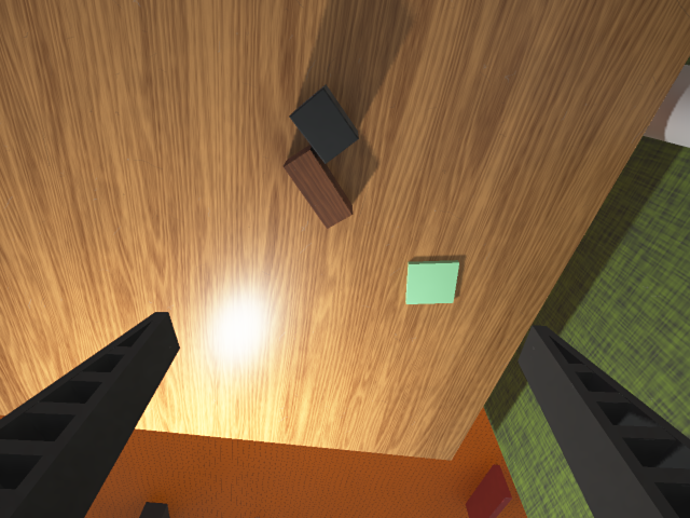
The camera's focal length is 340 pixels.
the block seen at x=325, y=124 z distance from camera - 13.8 inches.
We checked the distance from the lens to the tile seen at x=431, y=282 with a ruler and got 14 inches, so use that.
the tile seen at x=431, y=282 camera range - 14 inches.
